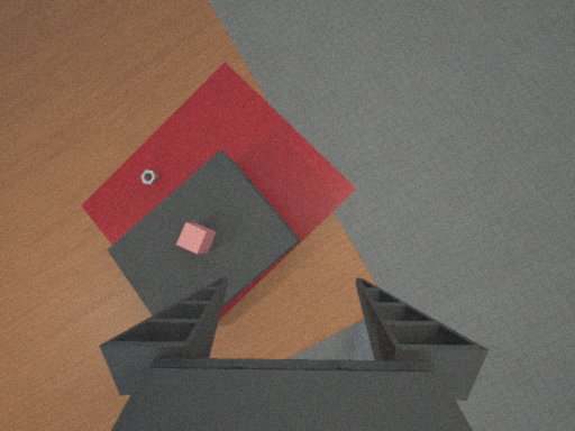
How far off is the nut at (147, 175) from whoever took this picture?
0.502 m
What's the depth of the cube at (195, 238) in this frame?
0.37 m
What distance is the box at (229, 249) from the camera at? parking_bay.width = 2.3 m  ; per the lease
0.398 m
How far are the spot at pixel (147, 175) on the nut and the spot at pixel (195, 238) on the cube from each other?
0.224 m
